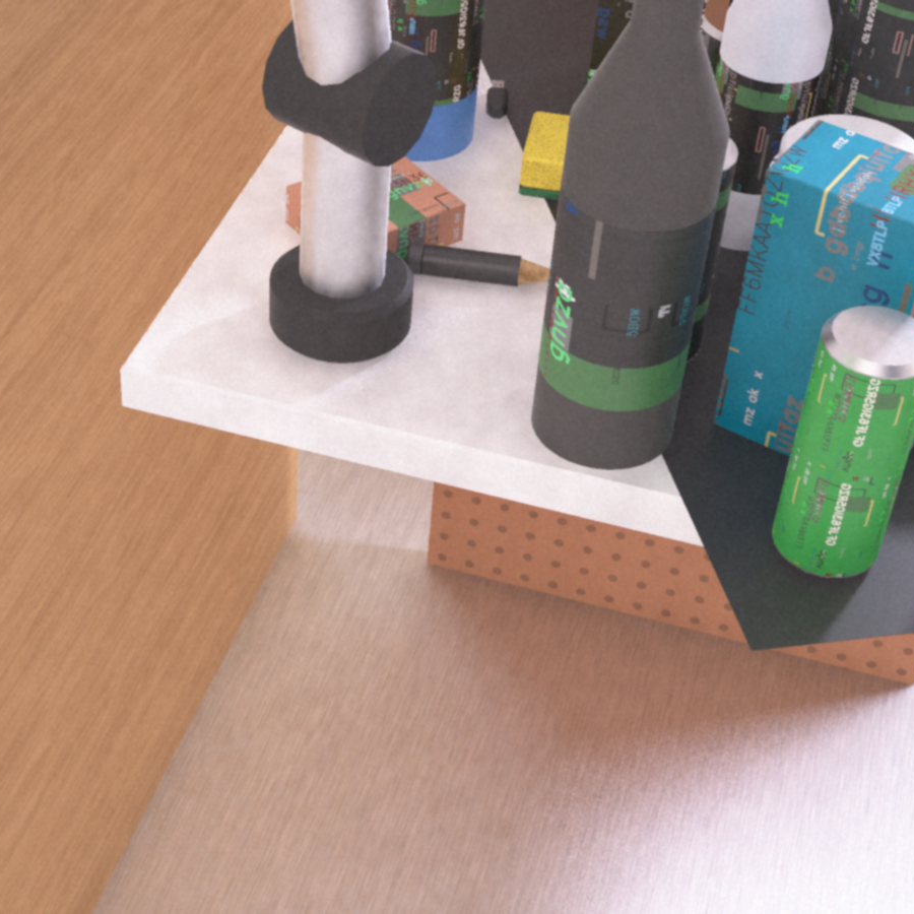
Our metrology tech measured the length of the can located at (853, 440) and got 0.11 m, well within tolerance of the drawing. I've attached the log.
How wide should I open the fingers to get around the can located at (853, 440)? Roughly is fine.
around 0.04 m
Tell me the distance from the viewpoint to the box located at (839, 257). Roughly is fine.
around 0.74 m
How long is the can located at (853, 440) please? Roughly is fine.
0.11 m
